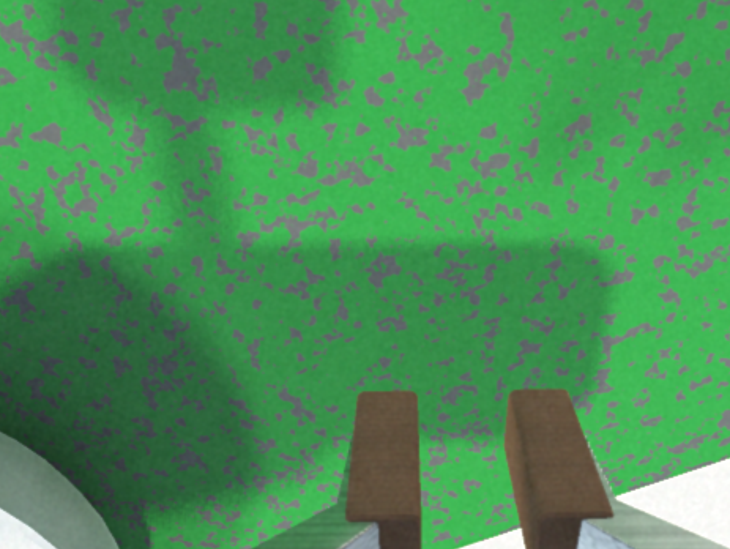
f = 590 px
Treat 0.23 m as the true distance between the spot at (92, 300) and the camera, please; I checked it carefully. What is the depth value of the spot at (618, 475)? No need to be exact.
0.25 m
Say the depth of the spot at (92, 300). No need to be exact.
0.23 m
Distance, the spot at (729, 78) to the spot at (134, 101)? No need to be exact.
0.19 m
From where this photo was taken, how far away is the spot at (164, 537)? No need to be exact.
0.29 m
